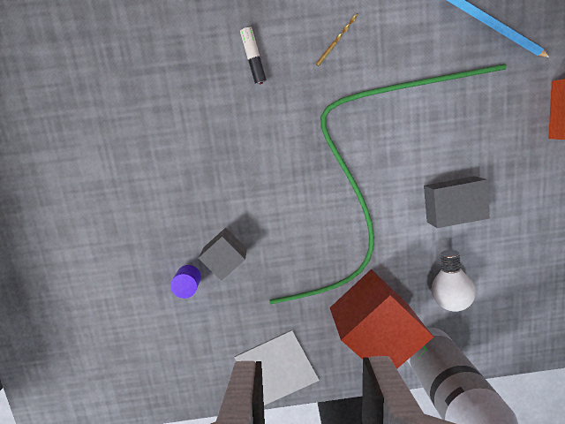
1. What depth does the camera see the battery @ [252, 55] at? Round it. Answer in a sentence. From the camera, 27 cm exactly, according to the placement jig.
The battery @ [252, 55] is at a depth of 27 cm.
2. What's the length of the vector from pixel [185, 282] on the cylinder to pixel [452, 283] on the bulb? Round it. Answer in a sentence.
The distance from pixel [185, 282] on the cylinder to pixel [452, 283] on the bulb is 22 cm.
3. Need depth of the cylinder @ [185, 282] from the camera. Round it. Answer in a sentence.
Seen from the camera, the cylinder @ [185, 282] lies at a depth of 30 cm.
